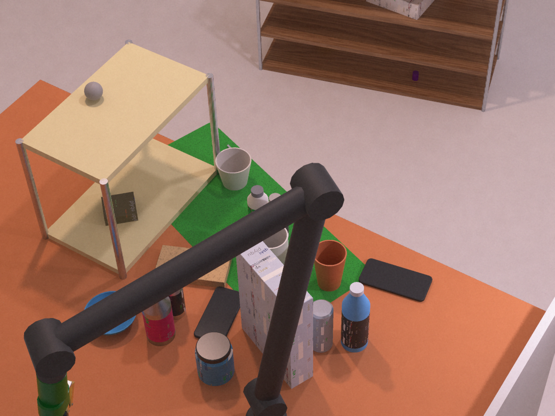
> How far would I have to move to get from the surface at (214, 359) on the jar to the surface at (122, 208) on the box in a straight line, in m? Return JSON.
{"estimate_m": 0.54}
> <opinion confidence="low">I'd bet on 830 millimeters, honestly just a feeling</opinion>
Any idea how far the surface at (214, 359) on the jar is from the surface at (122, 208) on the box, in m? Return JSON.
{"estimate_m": 0.54}
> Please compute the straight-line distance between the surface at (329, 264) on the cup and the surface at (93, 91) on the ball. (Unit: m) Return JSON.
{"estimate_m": 0.68}
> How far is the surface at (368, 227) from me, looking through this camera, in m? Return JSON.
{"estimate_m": 3.55}
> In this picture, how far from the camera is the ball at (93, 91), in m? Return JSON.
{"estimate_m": 2.52}
